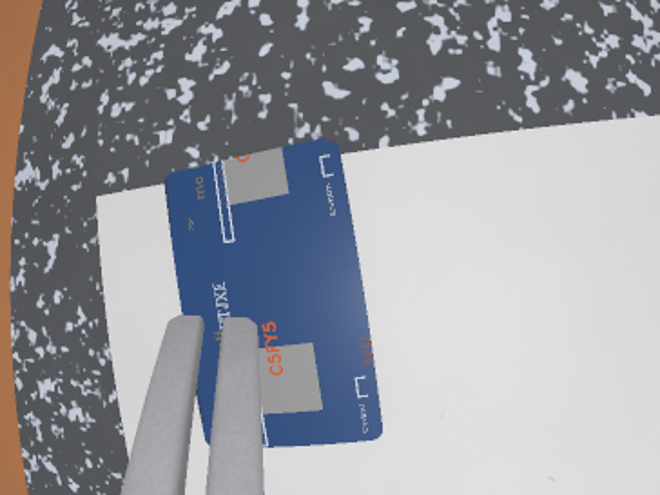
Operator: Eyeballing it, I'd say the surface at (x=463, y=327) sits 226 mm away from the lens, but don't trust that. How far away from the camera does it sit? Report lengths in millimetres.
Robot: 120 mm
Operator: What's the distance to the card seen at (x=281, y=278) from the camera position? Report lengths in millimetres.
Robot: 127 mm
